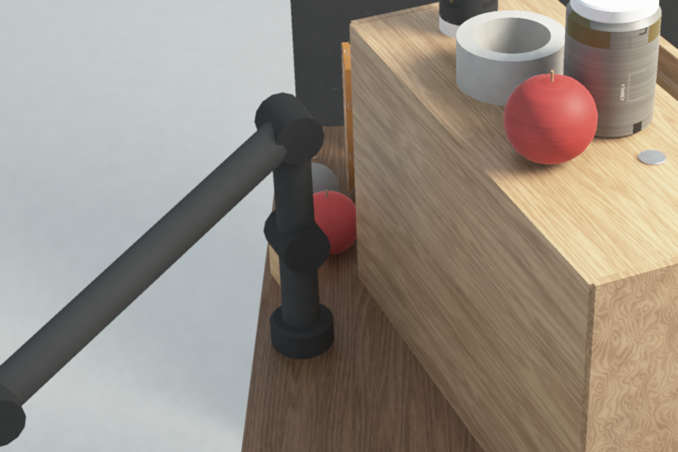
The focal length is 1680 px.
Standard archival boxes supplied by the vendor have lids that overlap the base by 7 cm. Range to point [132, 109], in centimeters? 414
